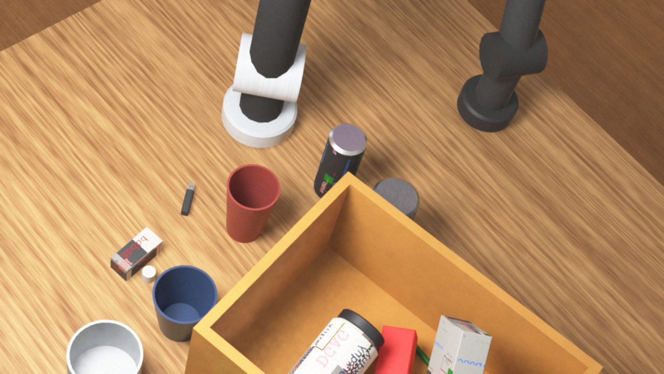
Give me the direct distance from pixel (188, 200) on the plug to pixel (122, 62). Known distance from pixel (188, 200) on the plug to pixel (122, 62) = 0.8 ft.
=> 0.8 ft
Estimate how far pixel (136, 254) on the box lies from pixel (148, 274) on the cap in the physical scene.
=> Straight line: 0.1 ft.
